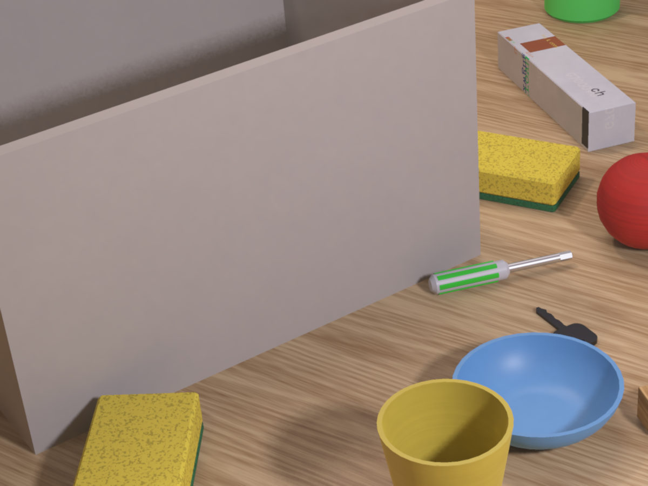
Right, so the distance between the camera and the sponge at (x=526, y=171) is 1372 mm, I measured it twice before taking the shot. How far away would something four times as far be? It works out to 5488 mm.
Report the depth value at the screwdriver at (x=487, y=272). The depth is 1263 mm.
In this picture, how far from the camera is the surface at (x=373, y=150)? 1190 mm from the camera.
